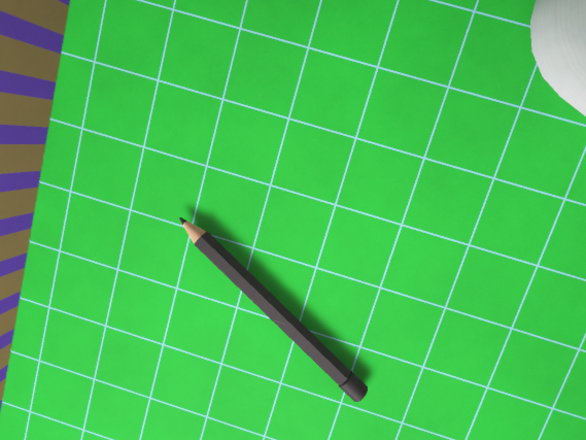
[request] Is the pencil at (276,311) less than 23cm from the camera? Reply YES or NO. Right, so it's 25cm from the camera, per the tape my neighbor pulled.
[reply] NO
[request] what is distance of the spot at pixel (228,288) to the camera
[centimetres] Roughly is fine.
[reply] 26cm
